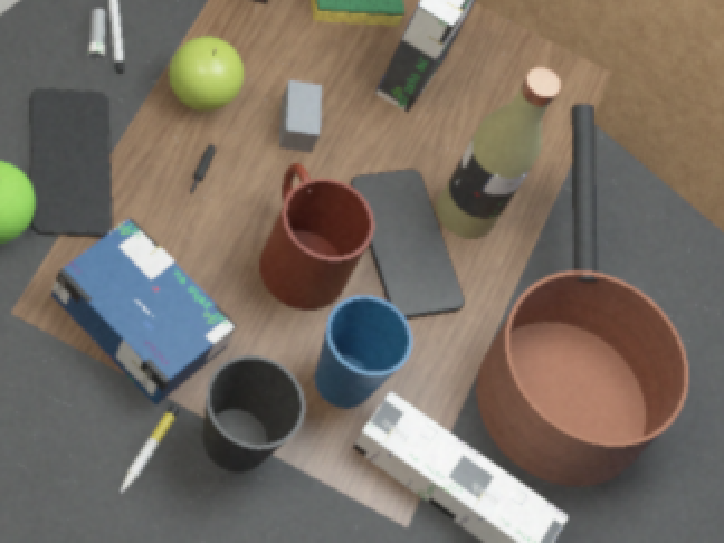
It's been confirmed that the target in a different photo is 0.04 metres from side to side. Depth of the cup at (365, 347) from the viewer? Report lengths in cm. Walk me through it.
True size ≈ 9.7 cm
Endpoints: (318, 386), (396, 308)
Size in the image = √((396 − 318)² + (386 − 308)²) = 110 px
Focal length ≈ 2150 px
Distance from the camera = focal length × true size / size in the image = 2150 × 9.7 / 110 = 189.6 cm
